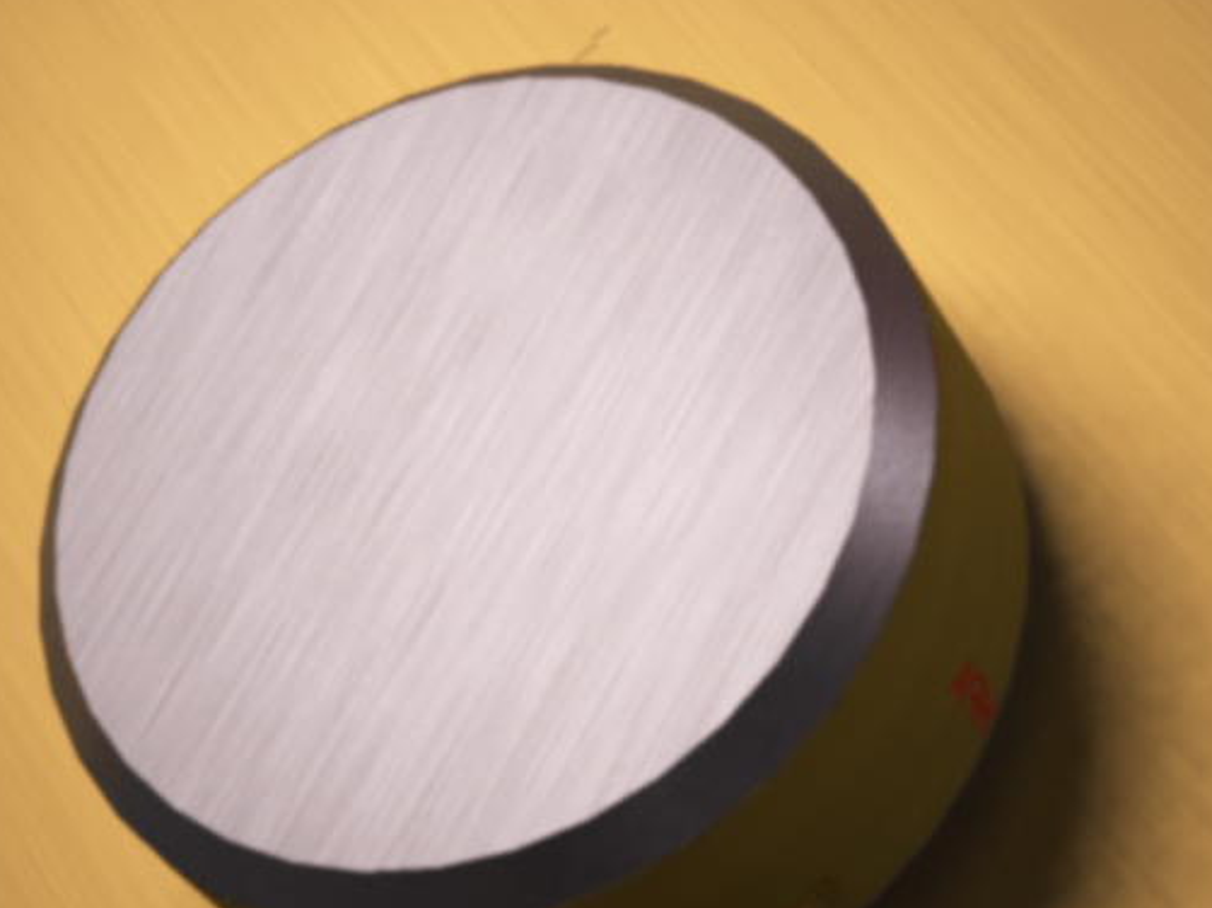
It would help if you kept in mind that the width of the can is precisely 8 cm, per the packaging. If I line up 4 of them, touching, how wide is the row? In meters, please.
0.32 meters
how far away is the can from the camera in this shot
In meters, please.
0.337 meters
